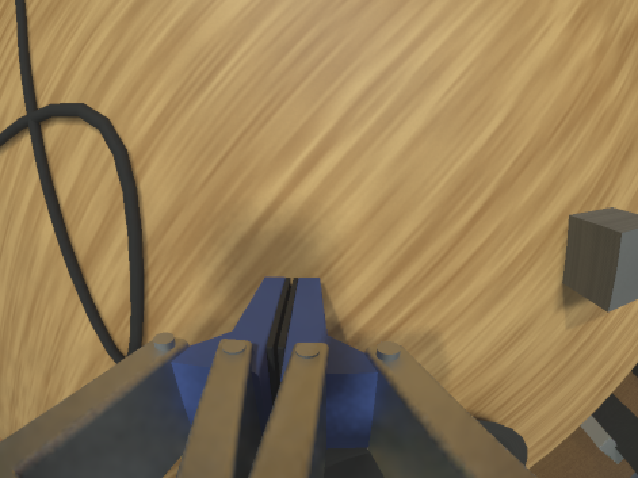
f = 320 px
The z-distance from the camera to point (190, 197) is 99 mm.
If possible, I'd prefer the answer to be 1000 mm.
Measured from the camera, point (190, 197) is 99 mm away.
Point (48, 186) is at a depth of 94 mm.
